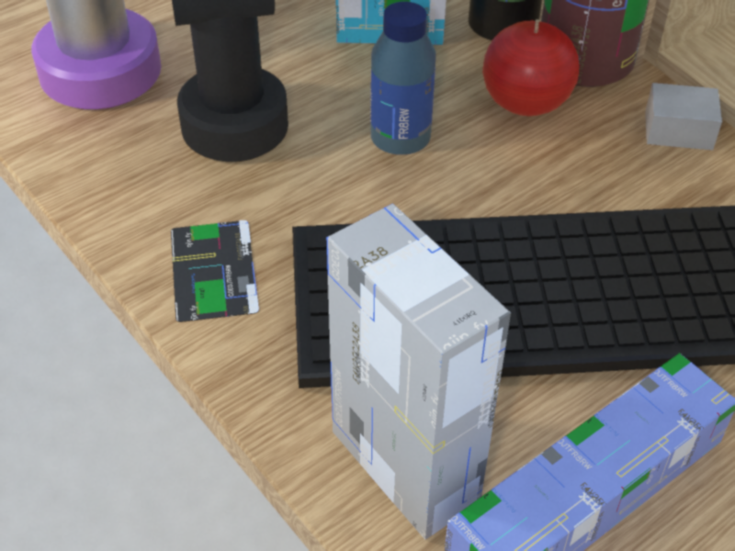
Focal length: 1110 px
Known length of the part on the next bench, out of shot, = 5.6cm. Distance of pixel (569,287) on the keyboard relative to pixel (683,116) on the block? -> Just about 18.9cm.
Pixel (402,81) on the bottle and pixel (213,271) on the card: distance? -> Around 18.7cm, point to point.
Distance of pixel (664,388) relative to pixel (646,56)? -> Straight line: 37cm.
